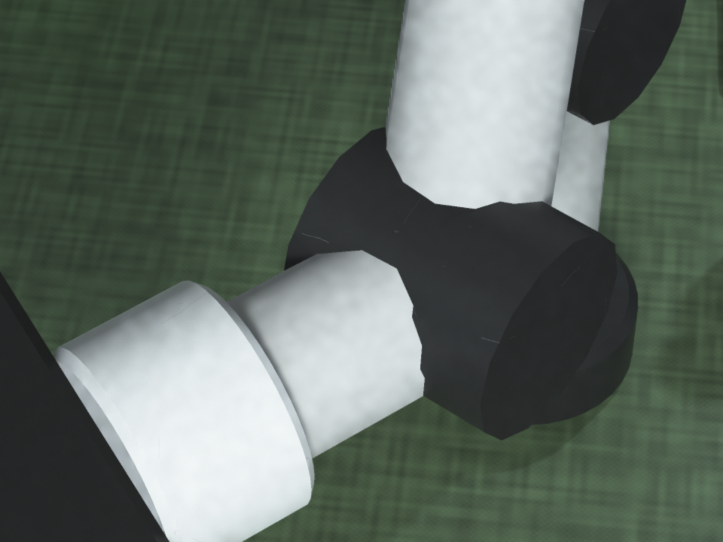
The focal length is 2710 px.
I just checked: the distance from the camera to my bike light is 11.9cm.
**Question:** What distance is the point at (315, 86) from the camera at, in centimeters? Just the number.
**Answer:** 121.4

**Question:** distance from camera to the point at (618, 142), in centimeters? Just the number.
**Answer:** 119.1

